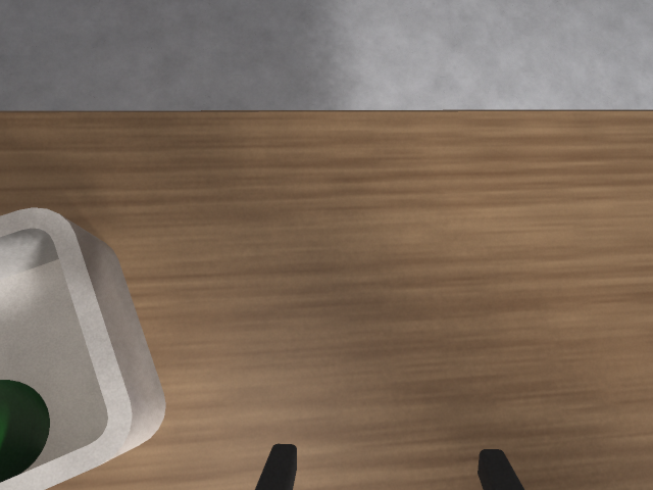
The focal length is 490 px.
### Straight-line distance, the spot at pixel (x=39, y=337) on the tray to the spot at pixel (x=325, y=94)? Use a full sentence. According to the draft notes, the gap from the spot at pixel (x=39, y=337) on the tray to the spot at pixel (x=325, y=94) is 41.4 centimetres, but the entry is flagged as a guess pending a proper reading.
The 3D distance between the spot at pixel (x=39, y=337) on the tray and the spot at pixel (x=325, y=94) comes to 84.8 centimetres.

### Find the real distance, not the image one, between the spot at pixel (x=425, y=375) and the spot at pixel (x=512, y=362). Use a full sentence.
Between the spot at pixel (x=425, y=375) and the spot at pixel (x=512, y=362), the distance is 4.2 centimetres.

